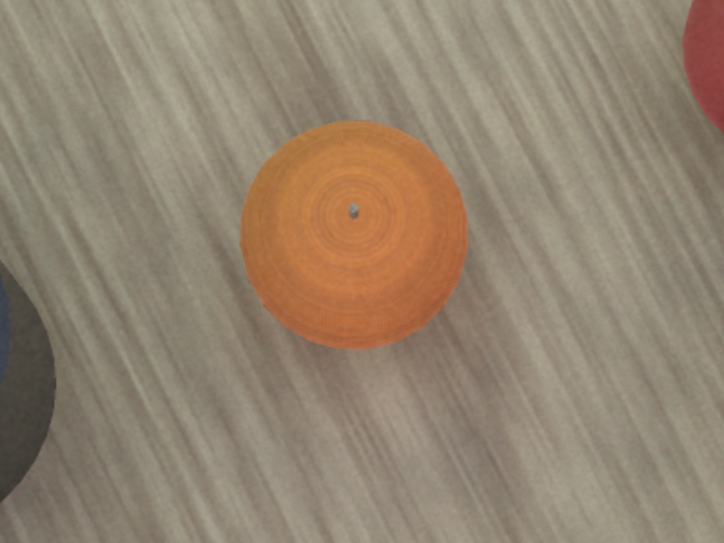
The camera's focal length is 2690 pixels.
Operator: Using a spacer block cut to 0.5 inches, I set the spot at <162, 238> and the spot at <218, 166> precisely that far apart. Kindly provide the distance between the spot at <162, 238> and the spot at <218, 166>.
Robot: 0.5 inches.
